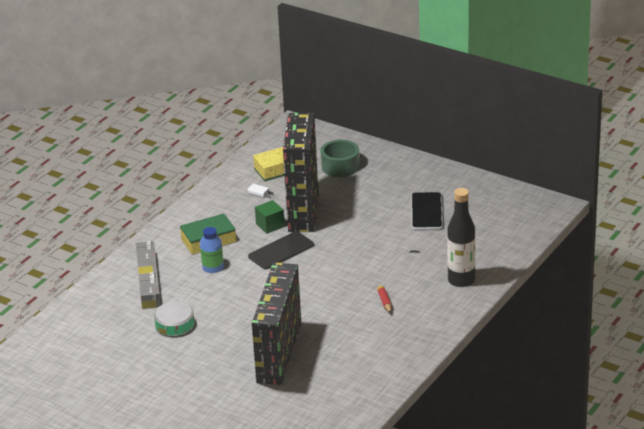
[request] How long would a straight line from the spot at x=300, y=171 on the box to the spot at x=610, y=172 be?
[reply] 2.17 m
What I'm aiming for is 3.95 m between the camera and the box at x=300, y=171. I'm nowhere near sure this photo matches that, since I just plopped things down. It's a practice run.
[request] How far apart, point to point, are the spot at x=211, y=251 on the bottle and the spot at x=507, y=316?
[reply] 0.9 m
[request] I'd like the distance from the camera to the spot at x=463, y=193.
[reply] 4.05 m
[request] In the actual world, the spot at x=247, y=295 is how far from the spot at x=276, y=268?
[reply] 0.21 m
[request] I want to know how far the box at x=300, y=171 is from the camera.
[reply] 4.27 m
